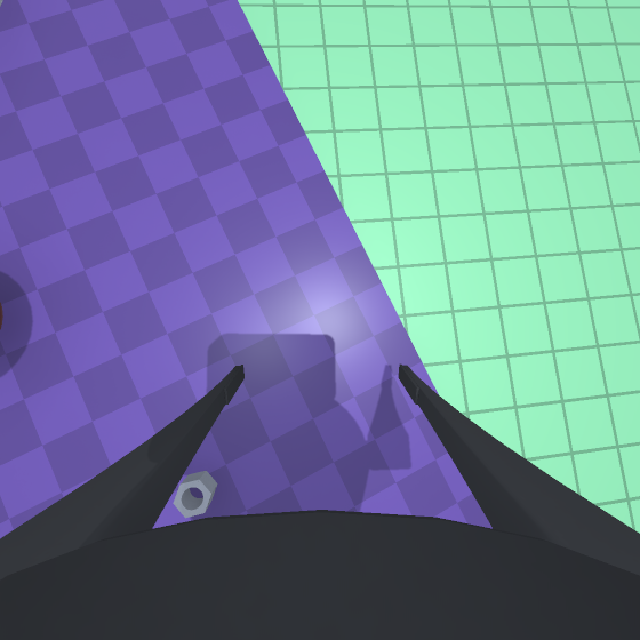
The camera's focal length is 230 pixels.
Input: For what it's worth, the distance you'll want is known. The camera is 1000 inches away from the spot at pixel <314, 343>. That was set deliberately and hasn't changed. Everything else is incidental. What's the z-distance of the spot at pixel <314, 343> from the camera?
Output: I think there's been a mix-up: it looks like 5 inches, not 1000 inches.
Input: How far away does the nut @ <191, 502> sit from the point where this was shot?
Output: Approximately 5 inches.
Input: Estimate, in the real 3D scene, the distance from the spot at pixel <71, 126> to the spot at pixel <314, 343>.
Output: Approximately 8 inches.
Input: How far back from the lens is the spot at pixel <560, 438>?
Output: Approximately 6 inches.
